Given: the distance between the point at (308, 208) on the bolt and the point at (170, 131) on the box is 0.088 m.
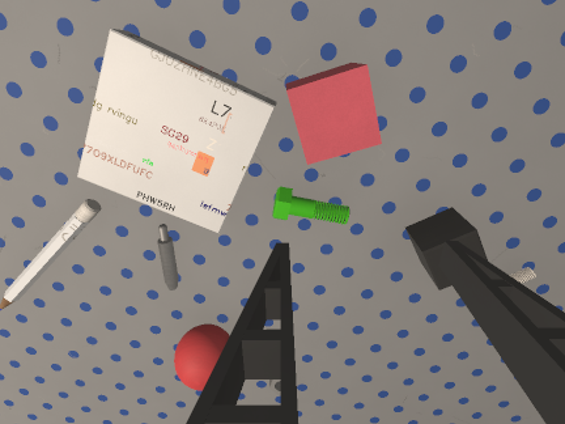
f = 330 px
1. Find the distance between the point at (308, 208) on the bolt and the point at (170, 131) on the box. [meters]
0.088 m
